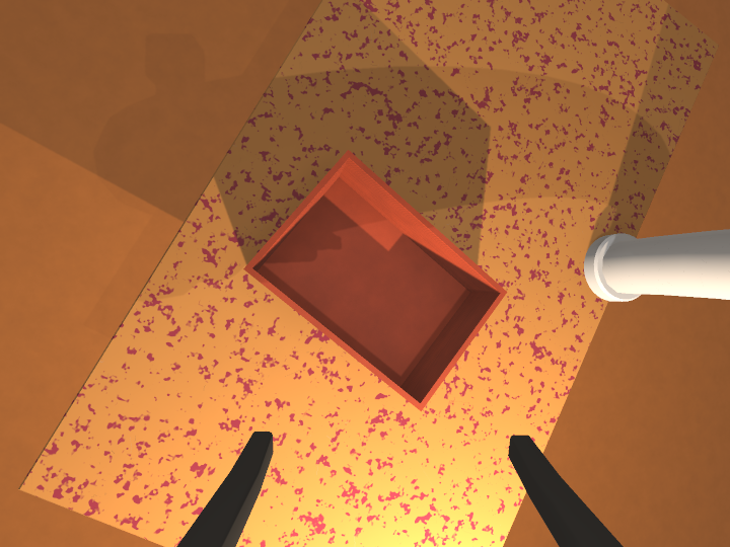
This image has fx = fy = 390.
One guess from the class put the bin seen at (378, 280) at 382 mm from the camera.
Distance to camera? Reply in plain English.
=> Its depth is about 457 mm.
